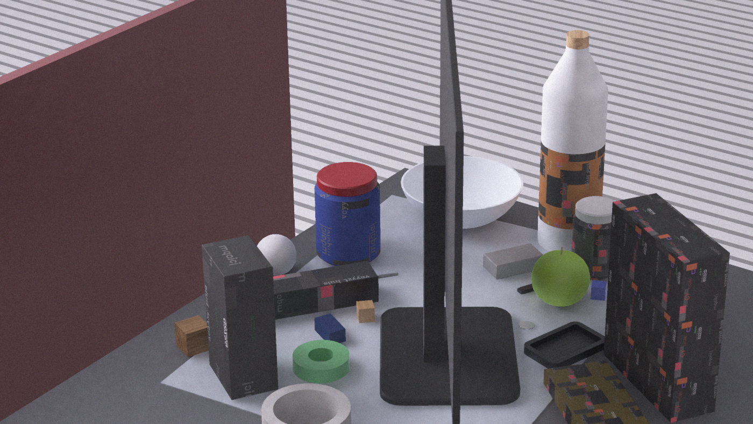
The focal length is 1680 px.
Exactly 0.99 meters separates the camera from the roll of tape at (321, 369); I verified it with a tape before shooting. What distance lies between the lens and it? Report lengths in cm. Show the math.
Depth ~ 99.0 cm (given)
Answer: 99.0 cm
